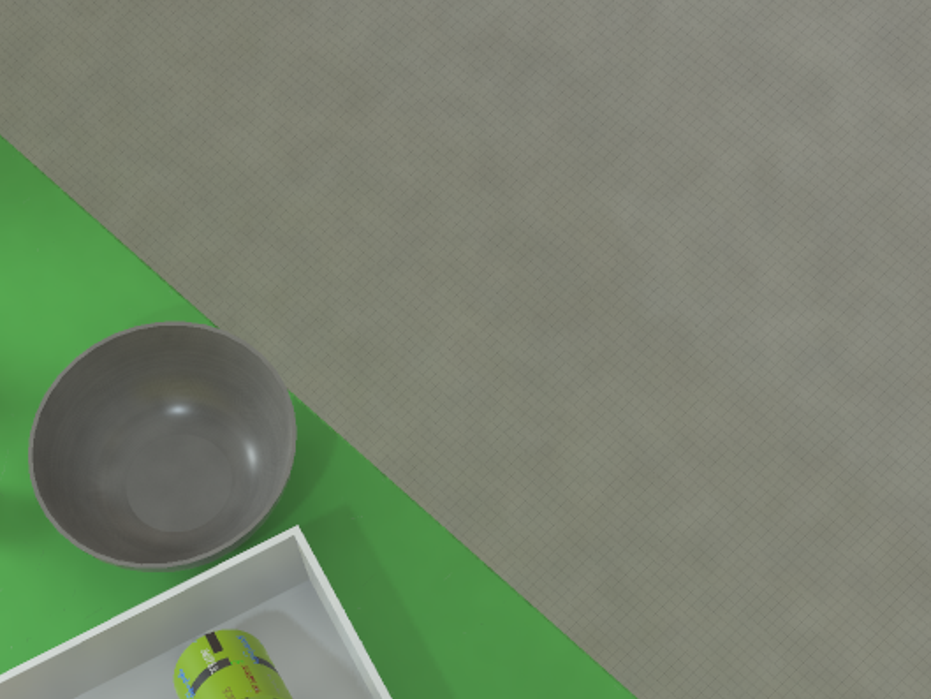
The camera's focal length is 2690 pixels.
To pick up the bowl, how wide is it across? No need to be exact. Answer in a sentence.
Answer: Measured across, the bowl comes to 17cm.
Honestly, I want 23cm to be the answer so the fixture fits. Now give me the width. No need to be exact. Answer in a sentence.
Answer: The bowl measures 17cm across.
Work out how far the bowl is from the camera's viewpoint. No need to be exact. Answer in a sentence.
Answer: The camera is separated from the bowl by 182cm.
